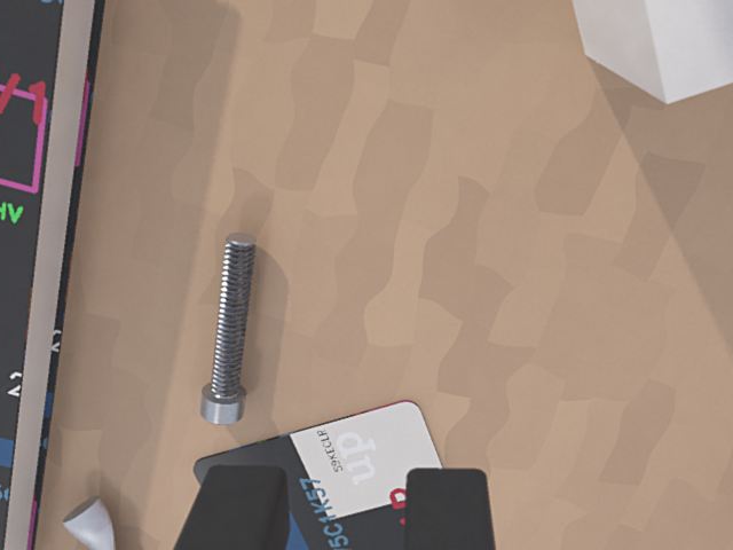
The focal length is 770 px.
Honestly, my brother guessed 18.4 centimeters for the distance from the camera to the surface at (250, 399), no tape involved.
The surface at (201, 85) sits 14.4 centimeters from the camera.
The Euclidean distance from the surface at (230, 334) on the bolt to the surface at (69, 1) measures 6.6 centimeters.
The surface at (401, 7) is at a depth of 13.7 centimeters.
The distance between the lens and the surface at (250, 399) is 17 centimeters.
